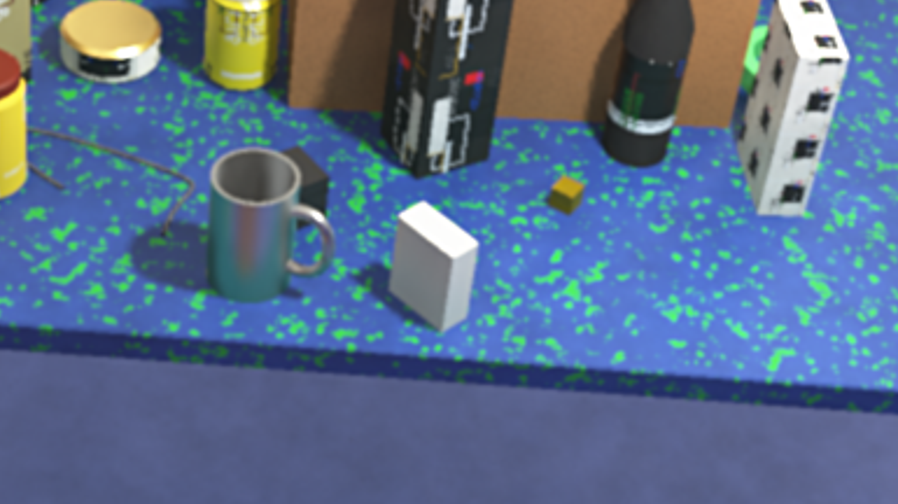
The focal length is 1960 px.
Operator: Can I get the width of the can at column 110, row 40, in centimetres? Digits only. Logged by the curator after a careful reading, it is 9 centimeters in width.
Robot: 9
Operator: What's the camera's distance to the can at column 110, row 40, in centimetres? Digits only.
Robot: 185
